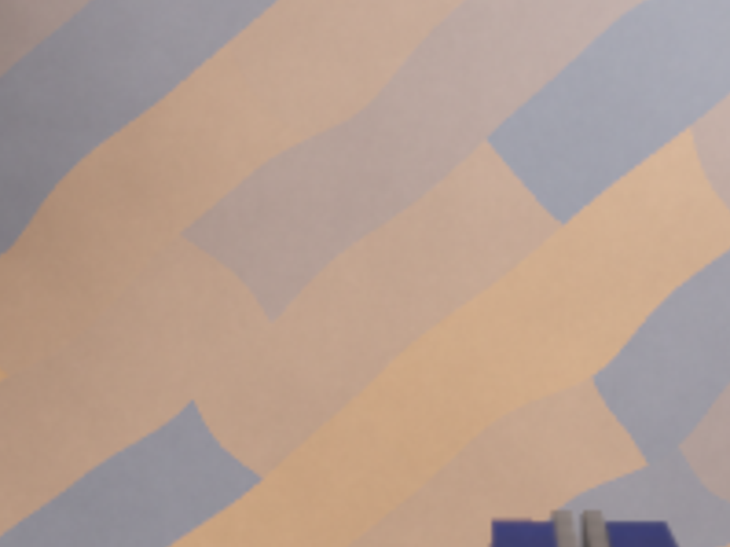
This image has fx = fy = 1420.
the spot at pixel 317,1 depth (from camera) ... 12.4 in
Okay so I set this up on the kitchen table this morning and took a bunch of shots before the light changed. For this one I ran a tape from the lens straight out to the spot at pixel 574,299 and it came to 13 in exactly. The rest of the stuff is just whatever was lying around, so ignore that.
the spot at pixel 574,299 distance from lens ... 13 in
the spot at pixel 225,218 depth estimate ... 12.9 in
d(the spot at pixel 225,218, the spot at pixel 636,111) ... 3.8 in
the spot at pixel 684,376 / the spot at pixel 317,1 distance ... 4.9 in
